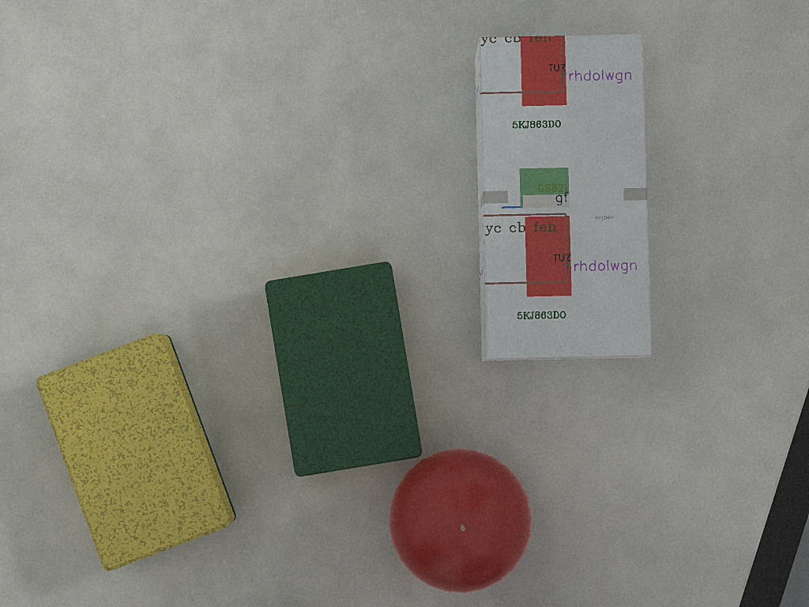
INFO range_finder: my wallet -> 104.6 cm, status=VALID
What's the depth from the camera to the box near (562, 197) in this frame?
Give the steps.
True size: about 8.8 cm
Opposite edges: (477, 199), (647, 195)
Size in pixels = sqrt((647 - 477)^2 + (199 - 195)^2) = 170 px
Focal length: about 1540 px
Distance = focal length * true size / size in pixels = 1540 * 8.8 / 170 = 79.7 cm
